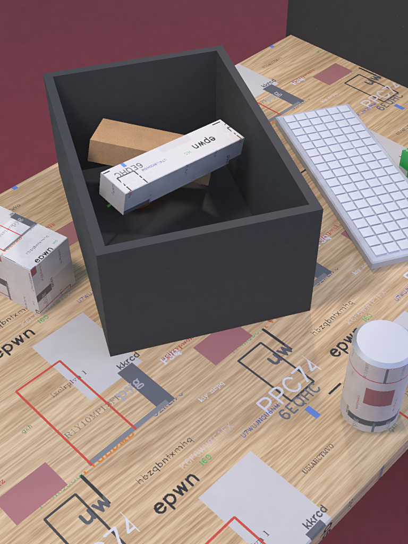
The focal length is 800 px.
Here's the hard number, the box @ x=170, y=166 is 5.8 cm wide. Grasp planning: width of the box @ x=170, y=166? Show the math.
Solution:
Real span ≈ 5.8 cm (given)
Answer: 5.8 cm
